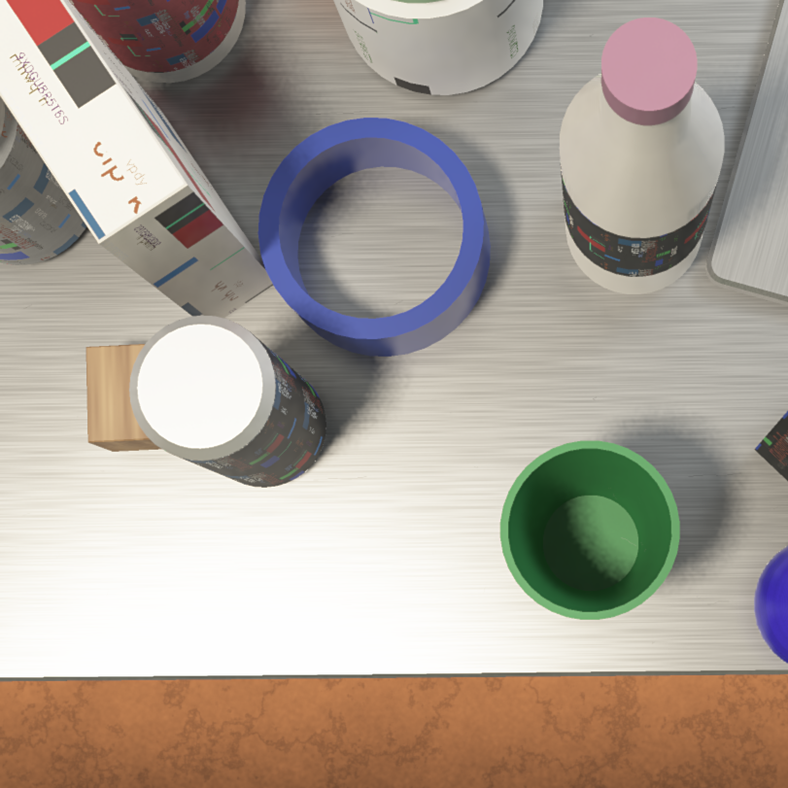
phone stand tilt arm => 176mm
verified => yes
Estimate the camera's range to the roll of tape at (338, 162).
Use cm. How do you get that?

Physical size ≈ 9.9 cm
Edges: (292, 150), (462, 320)
Size in the image = √((462 − 292)² + (320 − 150)²) = 240 px
Focal length ≈ 1830 px
Distance from the camera = focal length × physical size ÷ size in the image = 1830 × 9.9 ÷ 240 = 75.5 cm
